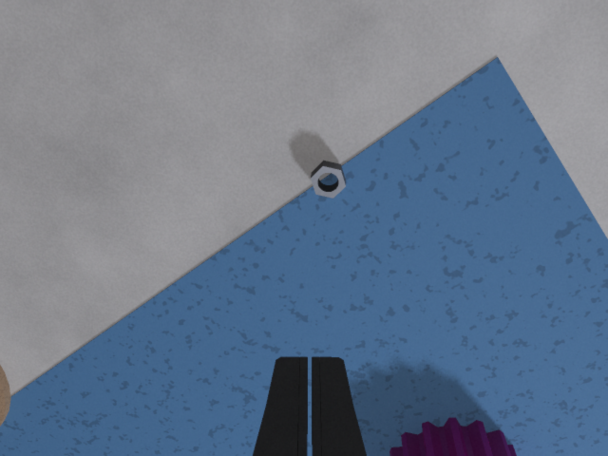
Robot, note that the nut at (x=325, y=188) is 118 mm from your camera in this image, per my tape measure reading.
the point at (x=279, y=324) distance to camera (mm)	141
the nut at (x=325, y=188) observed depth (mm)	118
